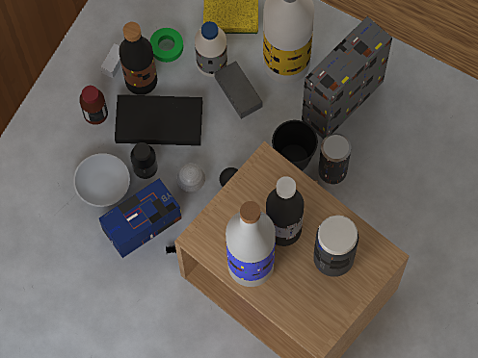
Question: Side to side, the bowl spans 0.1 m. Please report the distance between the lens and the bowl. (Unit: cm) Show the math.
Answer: Physical size ≈ 10.0 cm (your figure)
Edges: (73, 179), (129, 179)
Apparent size = 129 - 73 = 56 px
Focal length ≈ 1550 px
Distance from the camera = focal length · physical size / apparent size = 1550 · 10.0 / 56 = 276.8 cm
